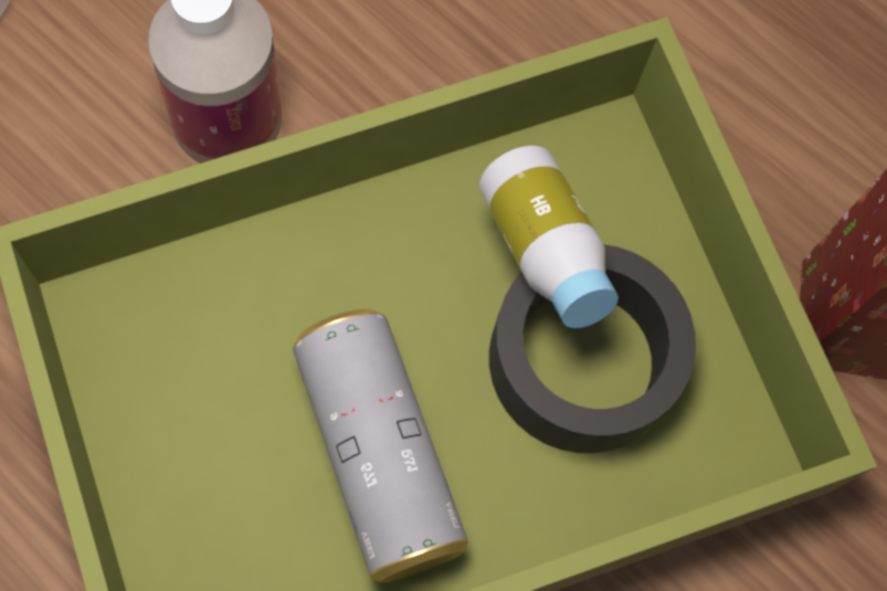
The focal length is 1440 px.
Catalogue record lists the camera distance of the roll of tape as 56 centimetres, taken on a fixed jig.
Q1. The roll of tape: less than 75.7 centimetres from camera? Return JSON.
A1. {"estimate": true}

